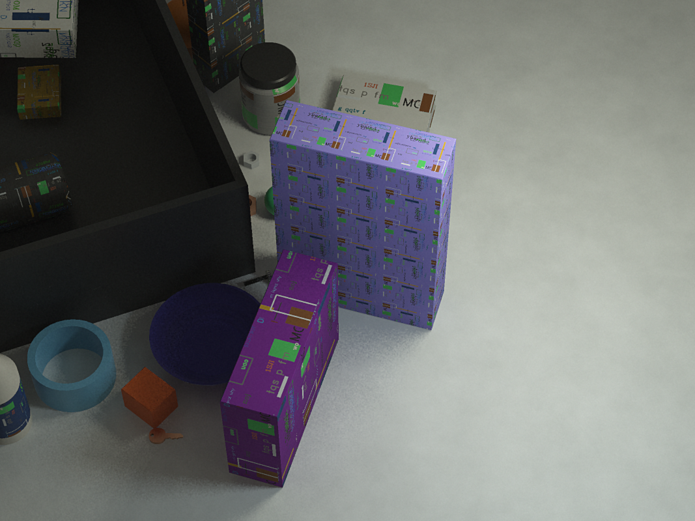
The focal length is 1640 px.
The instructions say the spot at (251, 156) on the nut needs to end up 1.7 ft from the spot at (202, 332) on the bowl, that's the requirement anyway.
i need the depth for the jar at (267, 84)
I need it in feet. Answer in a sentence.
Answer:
Relative to the camera, the jar at (267, 84) sits at a depth of 6.6 ft.
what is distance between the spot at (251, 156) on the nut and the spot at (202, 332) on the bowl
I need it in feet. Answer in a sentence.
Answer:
The spot at (251, 156) on the nut and the spot at (202, 332) on the bowl are 0.9 ft apart.
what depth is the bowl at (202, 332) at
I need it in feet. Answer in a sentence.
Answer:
In camera coordinates, the bowl at (202, 332) has a depth of 6.3 ft.
